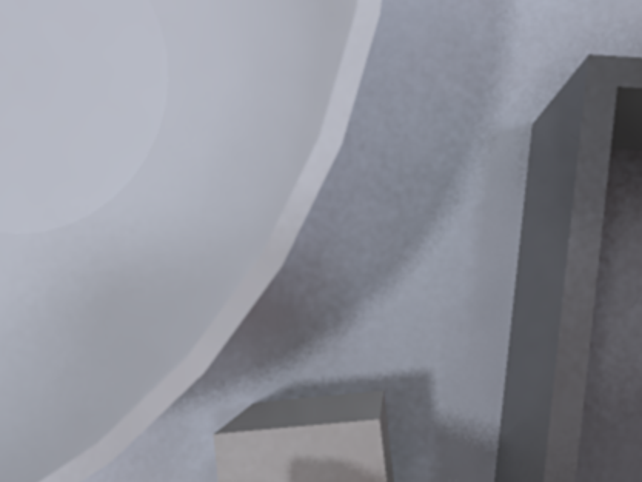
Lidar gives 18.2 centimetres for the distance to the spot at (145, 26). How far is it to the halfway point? That would be 9.1 centimetres.
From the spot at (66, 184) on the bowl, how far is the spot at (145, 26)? The Euclidean distance from the spot at (66, 184) on the bowl to the spot at (145, 26) measures 5.2 centimetres.
